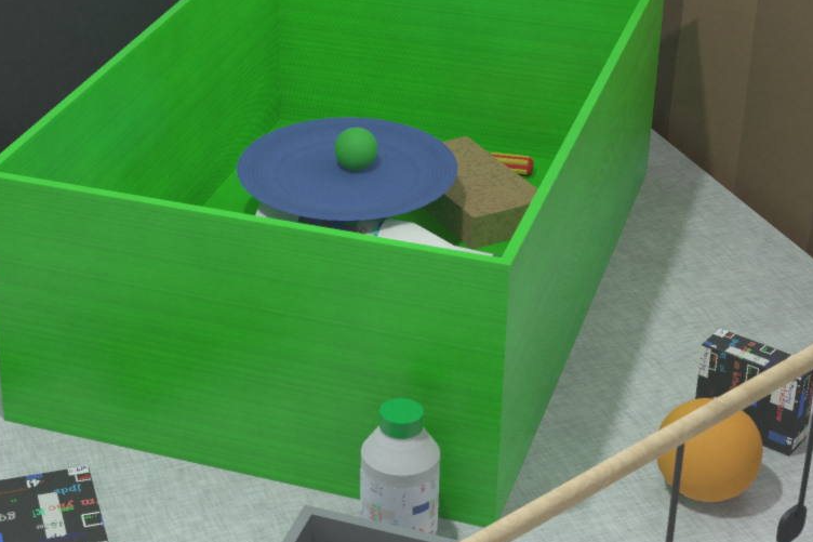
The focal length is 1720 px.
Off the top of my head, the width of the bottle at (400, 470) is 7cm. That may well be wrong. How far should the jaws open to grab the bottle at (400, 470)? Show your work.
Depth ≈ 117.6 cm
Opposite edges: (361, 465), (439, 467)
Span in pixels = √((439 - 361)² + (467 - 465)²) = 78 px
Actual span = depth × span in pixels / focal length = 117.6 × 78 / 1720 = 5.3 cm
